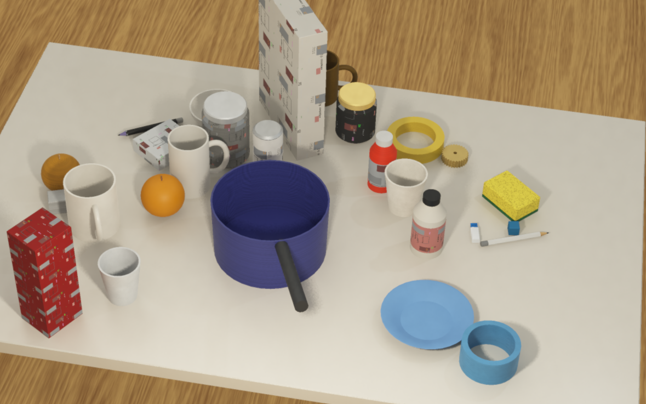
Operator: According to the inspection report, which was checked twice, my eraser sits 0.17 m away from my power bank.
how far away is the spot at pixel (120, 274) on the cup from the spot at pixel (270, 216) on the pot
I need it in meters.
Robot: 0.3
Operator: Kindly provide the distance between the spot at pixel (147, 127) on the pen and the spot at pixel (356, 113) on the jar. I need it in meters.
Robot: 0.4
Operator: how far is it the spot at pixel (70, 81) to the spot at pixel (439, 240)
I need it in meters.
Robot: 0.83
